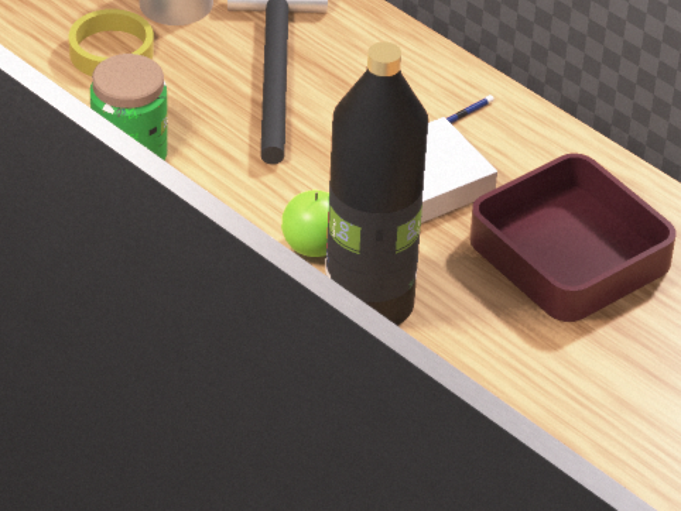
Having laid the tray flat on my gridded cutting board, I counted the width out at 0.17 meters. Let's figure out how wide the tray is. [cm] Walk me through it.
Real size ≈ 17.0 cm (from the question)
There's nothing to calculate: the width is 17.0 cm.
